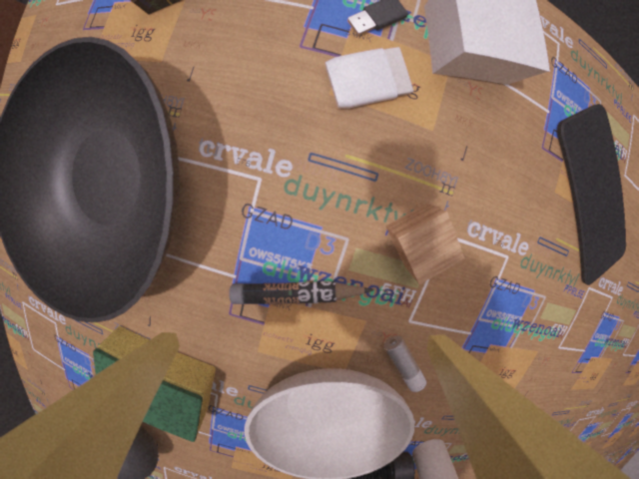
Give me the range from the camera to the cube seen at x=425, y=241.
approx. 14.8 cm
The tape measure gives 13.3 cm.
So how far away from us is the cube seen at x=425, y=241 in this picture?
13.3 cm
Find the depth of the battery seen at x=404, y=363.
approx. 16.8 cm
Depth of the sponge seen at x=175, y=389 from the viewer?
approx. 14.7 cm
